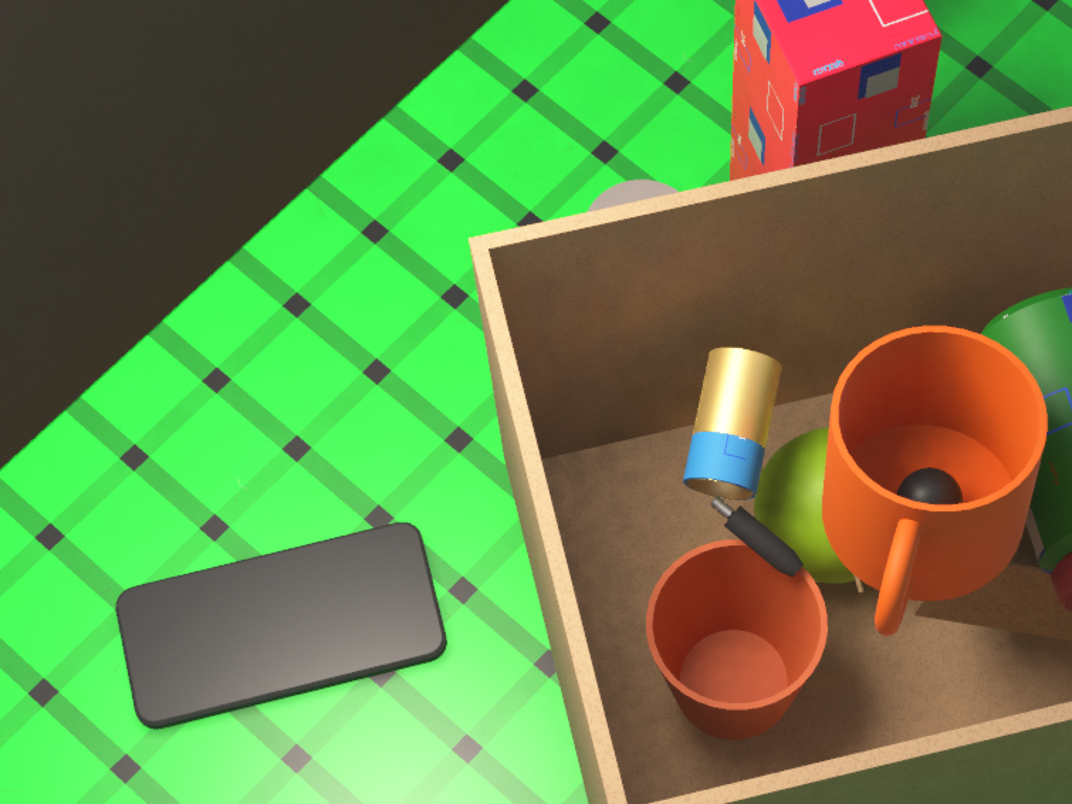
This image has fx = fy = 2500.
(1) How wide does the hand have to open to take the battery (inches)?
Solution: 1.3 in
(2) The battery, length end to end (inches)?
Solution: 2.6 in
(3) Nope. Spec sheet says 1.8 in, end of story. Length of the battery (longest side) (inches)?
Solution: 1.8 in
